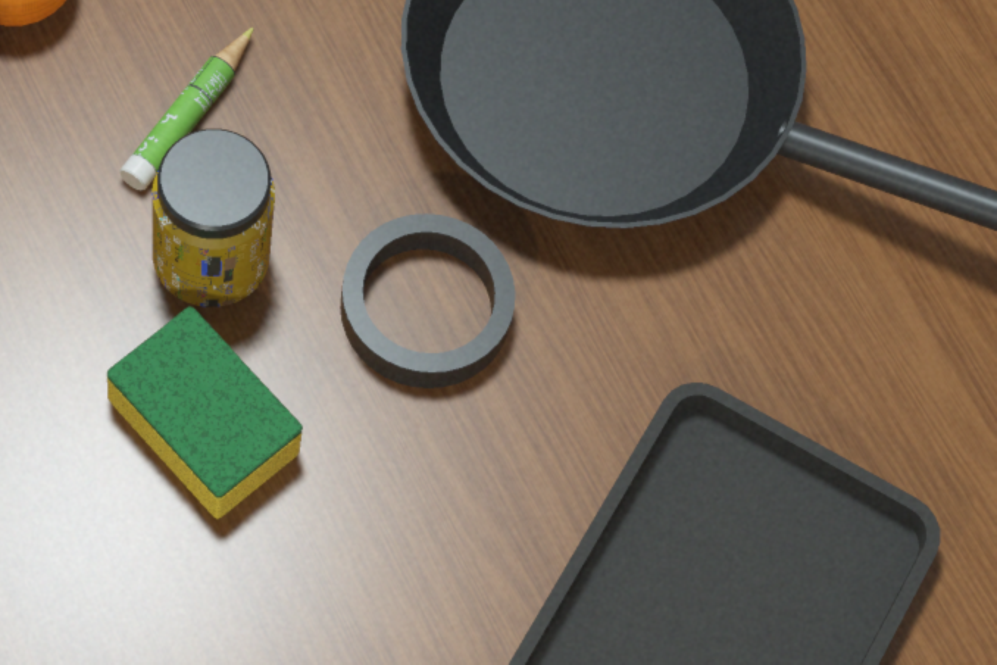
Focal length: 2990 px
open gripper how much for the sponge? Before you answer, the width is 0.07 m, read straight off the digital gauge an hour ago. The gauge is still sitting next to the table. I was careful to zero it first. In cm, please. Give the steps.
Real size ≈ 7.0 cm (from the question)
So the width is 7.0 cm.
